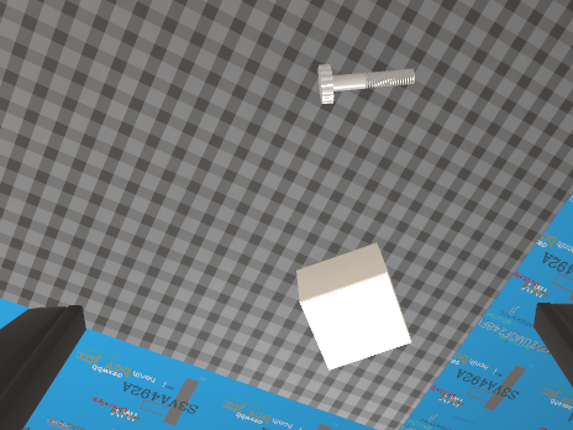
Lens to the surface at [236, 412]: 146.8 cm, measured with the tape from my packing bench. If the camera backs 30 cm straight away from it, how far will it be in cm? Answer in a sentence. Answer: That would be 176.8 cm.
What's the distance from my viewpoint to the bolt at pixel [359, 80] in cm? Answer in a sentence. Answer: The z-distance from the camera to the bolt at pixel [359, 80] is 33.8 cm.
